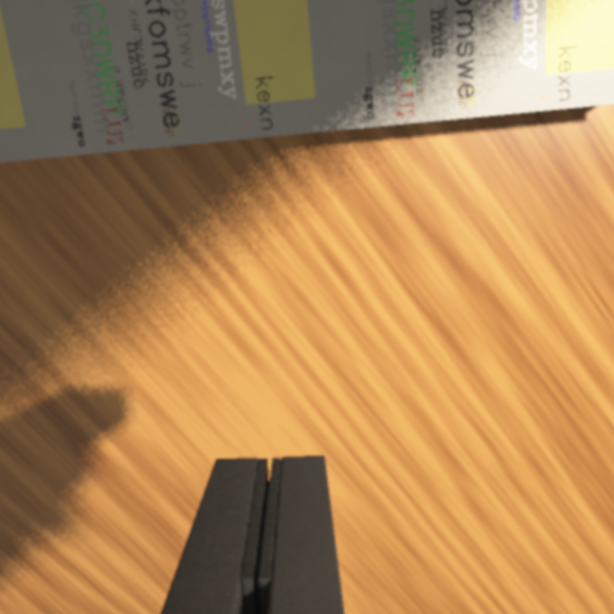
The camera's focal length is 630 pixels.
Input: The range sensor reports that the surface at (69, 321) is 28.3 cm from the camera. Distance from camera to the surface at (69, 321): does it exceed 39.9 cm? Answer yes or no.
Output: No
